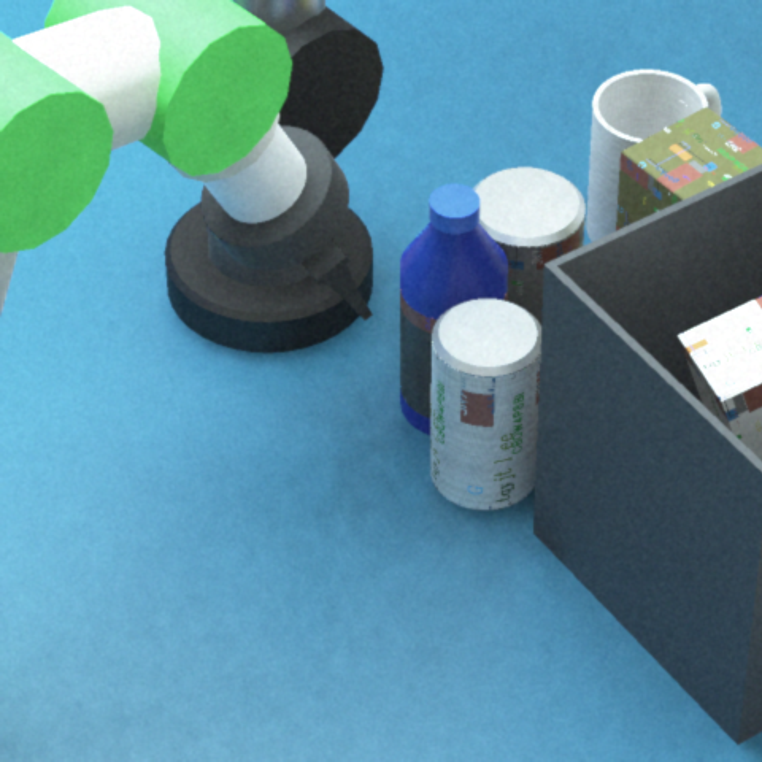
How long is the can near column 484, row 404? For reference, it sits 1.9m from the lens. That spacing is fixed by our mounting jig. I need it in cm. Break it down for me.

Distance ≈ 190.0 cm, as given
Endpoints: (484, 510), (487, 299)
Size in pixels = √((487 - 484)² + (510 - 299)²) = 211 px
Focal length ≈ 3110 px
True size = distance · size in pixels / focal length = 190.0 · 211 / 3110 = 12.9 cm
